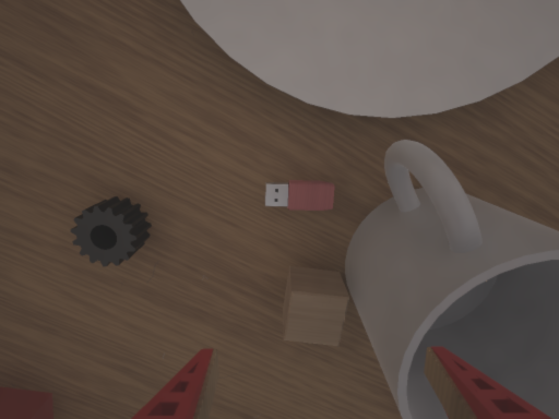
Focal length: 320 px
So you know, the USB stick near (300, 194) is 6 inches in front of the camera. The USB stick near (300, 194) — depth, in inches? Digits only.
6
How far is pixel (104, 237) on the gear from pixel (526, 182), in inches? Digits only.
8.3
